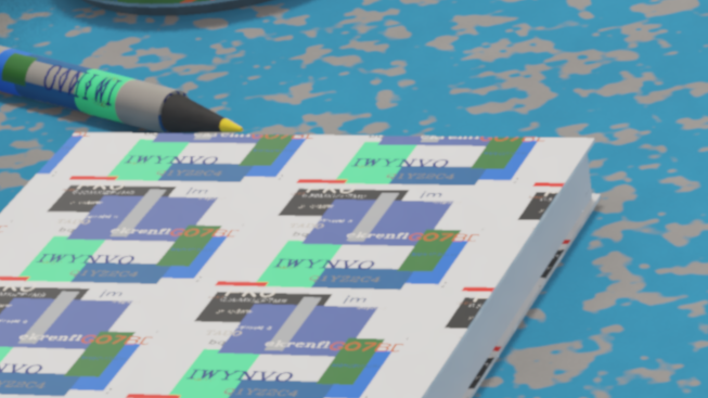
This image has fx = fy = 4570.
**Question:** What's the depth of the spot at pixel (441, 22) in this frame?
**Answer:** Estimated at 119 cm.

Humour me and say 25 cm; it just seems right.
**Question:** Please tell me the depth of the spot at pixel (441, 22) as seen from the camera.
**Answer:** 119 cm.

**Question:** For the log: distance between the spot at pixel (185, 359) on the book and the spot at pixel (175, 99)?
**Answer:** ~17 cm

